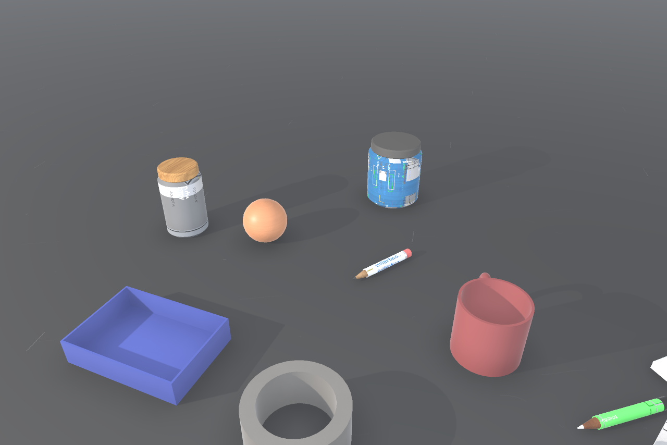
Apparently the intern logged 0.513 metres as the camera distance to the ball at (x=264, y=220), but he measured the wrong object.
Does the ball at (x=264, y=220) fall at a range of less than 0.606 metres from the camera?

No.

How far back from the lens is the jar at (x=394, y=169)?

0.833 metres.

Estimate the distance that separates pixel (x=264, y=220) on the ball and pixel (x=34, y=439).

0.378 metres.

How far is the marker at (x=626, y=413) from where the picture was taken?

0.515 metres.

